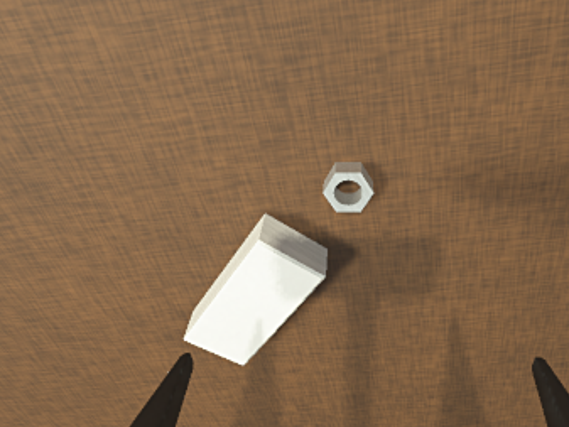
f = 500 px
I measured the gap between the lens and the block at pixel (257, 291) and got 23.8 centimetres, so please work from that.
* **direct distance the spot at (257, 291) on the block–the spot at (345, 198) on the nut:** 6.1 centimetres
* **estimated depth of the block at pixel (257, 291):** 23.8 centimetres
